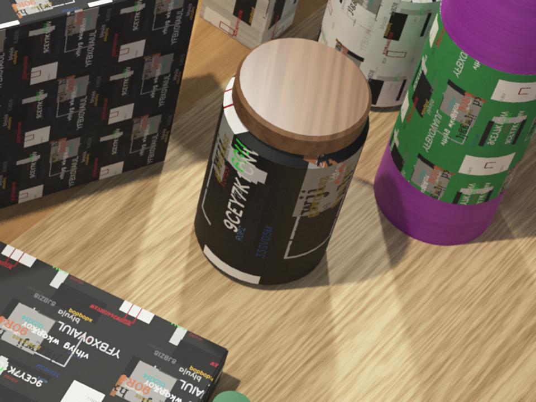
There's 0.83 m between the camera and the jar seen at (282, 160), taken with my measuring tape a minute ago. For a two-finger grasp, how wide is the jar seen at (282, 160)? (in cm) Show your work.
Depth ≈ 83.0 cm (as stated)
Edge pixels: (213, 138), (349, 184)
Apparent span = √((349 − 213)² + (184 − 138)²) = 144 px
Focal length ≈ 1540 px
Physical span = depth × apparent span ÷ focal length = 83.0 × 144 ÷ 1540 = 7.8 cm
